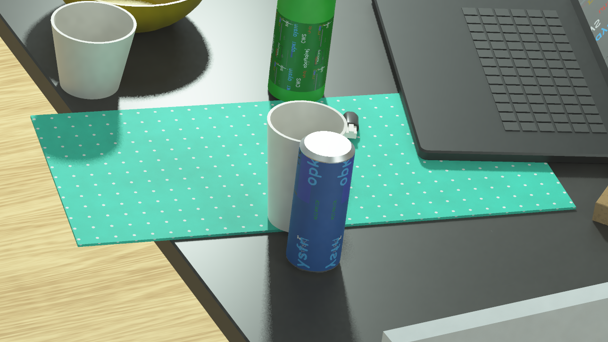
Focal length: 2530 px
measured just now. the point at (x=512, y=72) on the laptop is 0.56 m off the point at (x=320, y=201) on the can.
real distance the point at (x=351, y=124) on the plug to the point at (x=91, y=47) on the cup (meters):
0.34
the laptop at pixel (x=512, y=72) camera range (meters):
3.38
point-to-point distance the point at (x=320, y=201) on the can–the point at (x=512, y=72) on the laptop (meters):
0.56
